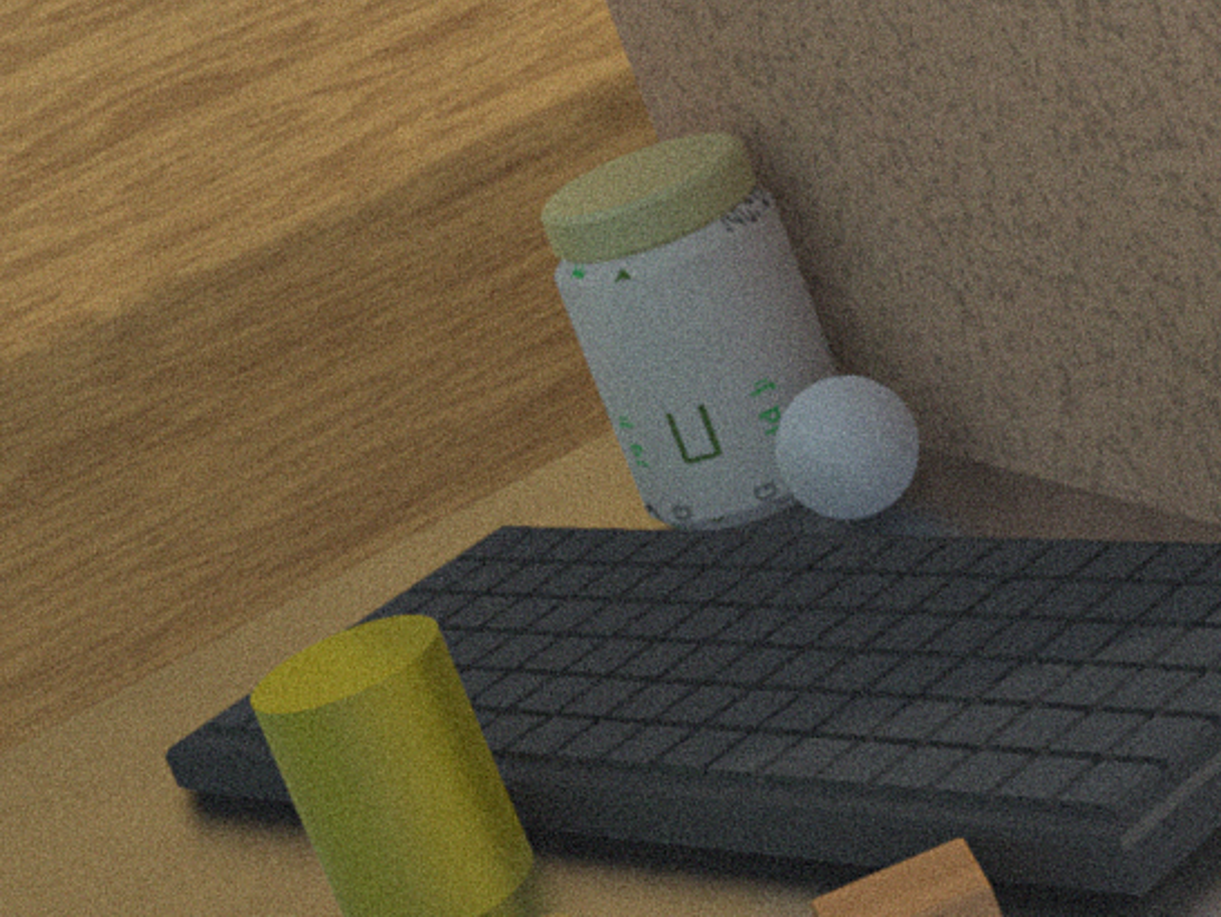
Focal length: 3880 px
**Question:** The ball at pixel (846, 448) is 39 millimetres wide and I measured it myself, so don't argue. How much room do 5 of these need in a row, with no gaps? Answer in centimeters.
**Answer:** 19.5 cm

